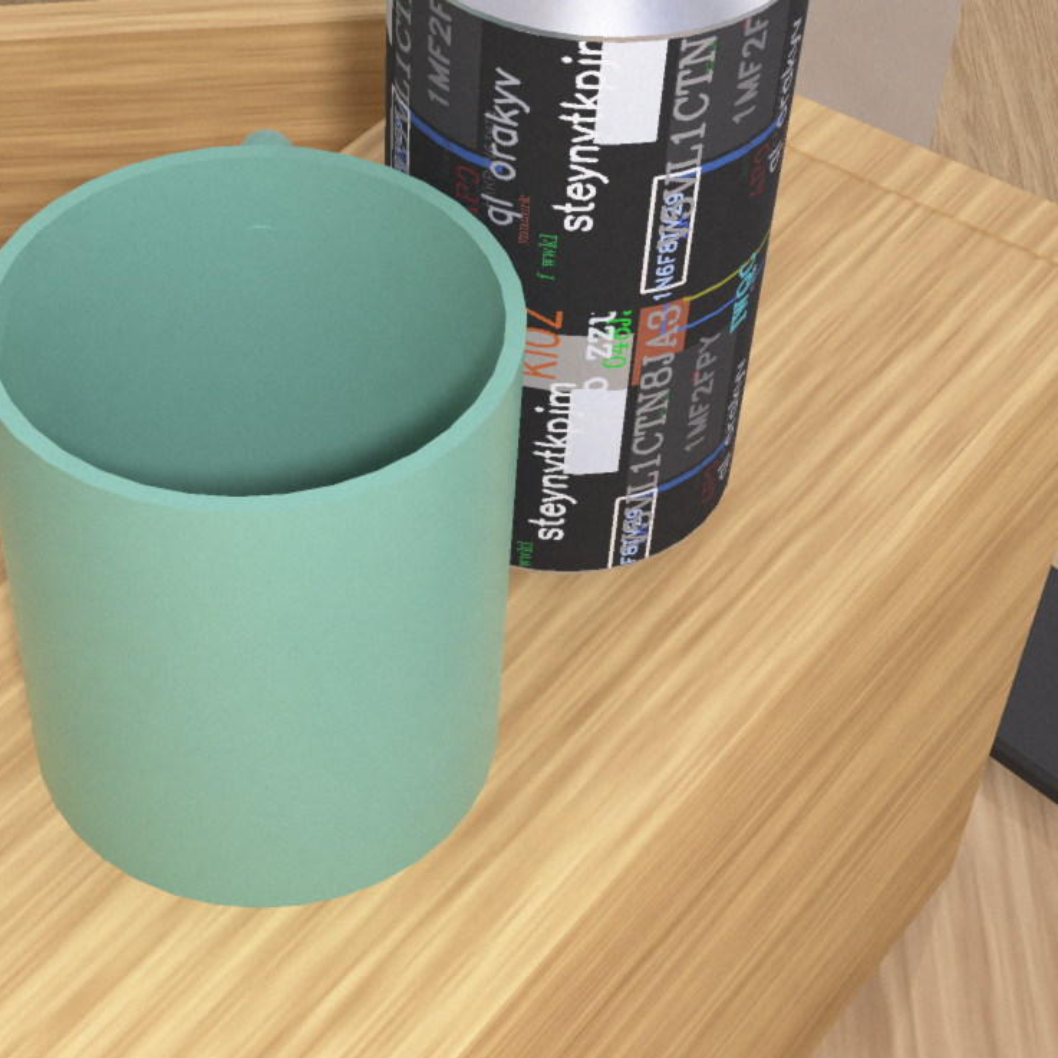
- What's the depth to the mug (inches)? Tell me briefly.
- Around 12.4 inches.
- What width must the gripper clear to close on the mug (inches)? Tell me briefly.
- Looks like 3 inches.
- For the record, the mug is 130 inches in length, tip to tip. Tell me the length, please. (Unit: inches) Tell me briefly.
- That 130 inches doesn't fit this picture. I'd estimate 4.7 inches.
